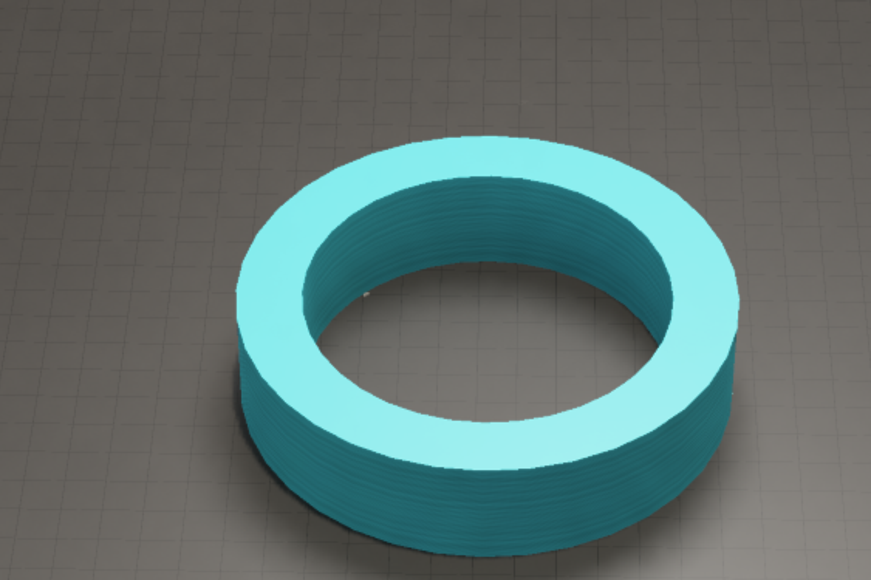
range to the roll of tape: 68.2 centimetres
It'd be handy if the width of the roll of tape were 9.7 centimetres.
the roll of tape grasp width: 10 centimetres
